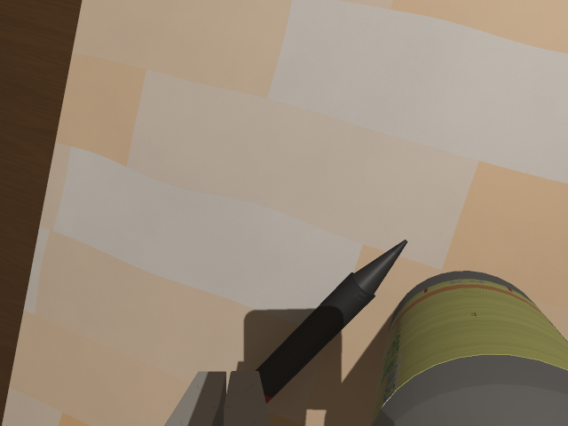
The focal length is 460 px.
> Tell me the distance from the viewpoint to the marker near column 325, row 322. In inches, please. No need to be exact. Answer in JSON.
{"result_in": 7}
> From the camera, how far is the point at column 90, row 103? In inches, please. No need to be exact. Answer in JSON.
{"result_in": 9}
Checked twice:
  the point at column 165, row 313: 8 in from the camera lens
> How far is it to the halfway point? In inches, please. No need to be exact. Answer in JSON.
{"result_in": 4}
